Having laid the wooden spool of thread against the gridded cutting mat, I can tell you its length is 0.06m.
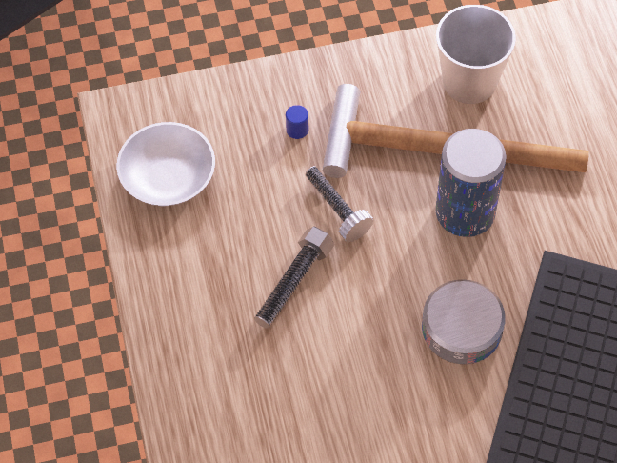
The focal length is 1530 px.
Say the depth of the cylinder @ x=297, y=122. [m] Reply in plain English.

I'd estimate 1.7m.

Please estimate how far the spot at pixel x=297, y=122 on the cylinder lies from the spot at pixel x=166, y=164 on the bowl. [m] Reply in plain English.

About 0.15m apart.

